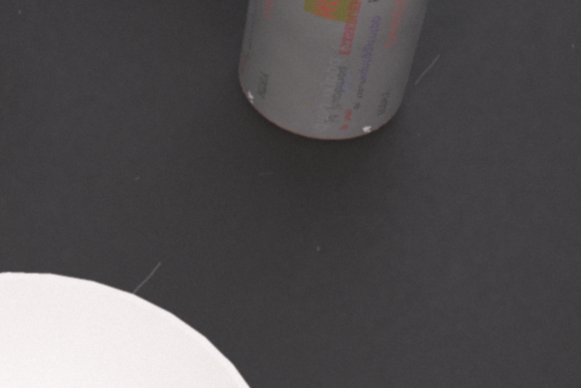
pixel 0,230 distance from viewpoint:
713 mm
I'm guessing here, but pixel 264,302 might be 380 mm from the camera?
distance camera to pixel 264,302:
707 mm
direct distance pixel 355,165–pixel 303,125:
28 mm
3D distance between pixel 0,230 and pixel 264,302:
110 mm
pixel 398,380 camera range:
691 mm
